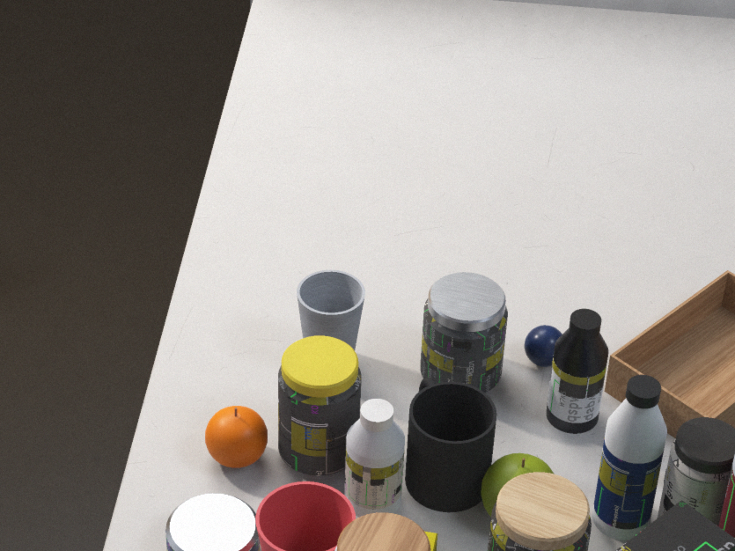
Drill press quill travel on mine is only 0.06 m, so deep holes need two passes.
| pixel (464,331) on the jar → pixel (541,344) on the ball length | 0.11 m. |
